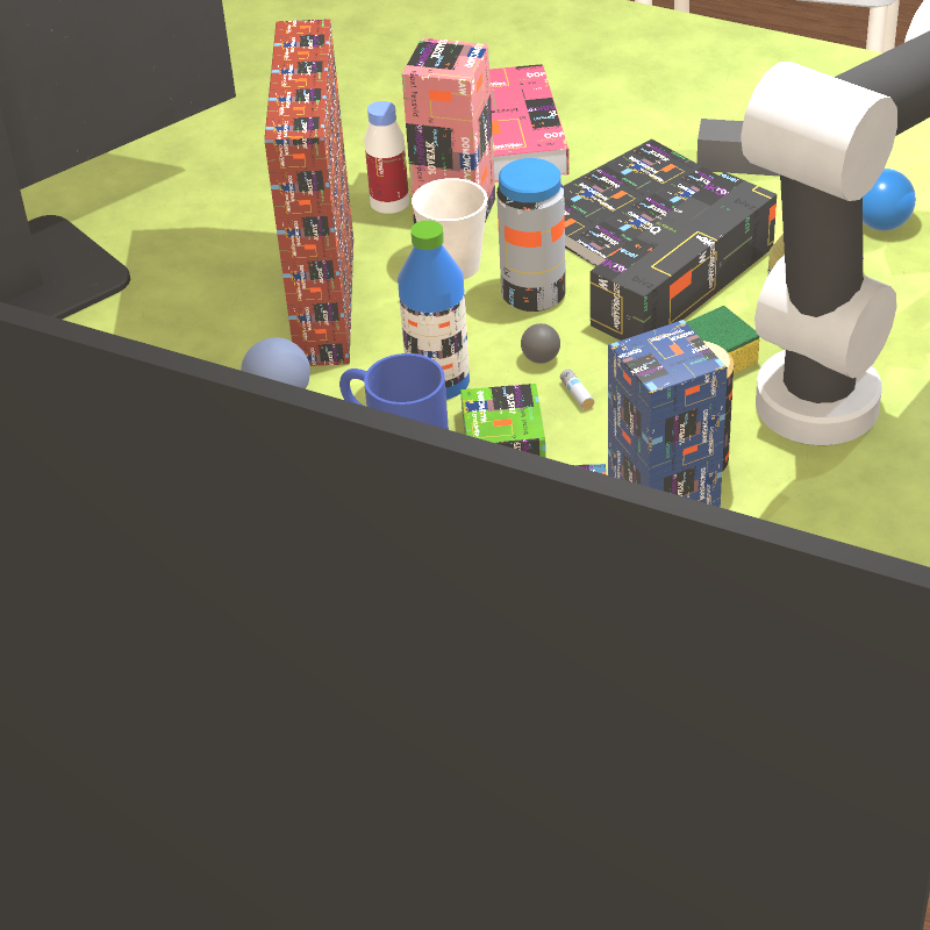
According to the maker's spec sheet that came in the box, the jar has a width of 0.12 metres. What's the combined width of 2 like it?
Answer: 0.24 metres
